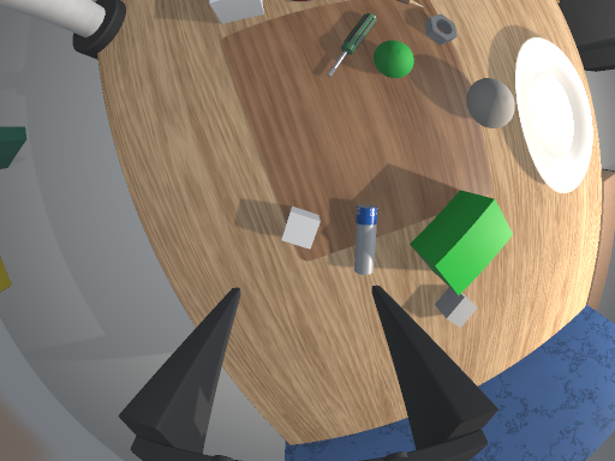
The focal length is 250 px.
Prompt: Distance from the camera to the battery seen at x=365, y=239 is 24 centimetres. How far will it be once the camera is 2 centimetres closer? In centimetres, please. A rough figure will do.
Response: 22 centimetres

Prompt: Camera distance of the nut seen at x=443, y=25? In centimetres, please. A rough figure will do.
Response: Approximately 19 centimetres

